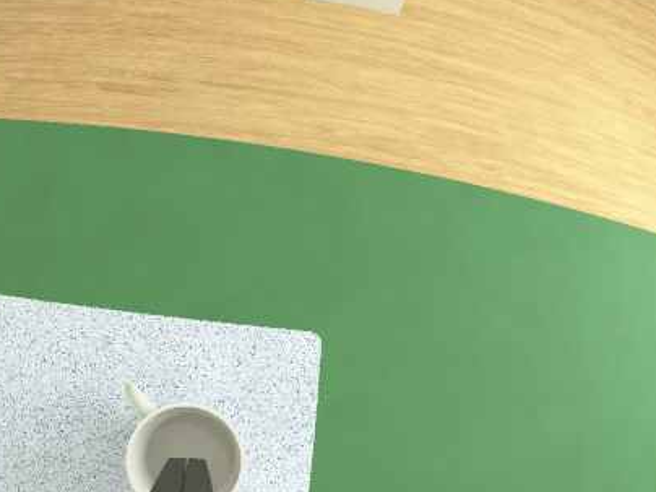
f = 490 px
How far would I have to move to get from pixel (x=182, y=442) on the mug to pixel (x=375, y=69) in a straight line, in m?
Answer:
1.372
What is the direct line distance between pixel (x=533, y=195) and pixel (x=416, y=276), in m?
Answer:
1.104
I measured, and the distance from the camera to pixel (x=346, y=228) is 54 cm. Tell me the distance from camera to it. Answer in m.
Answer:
0.54
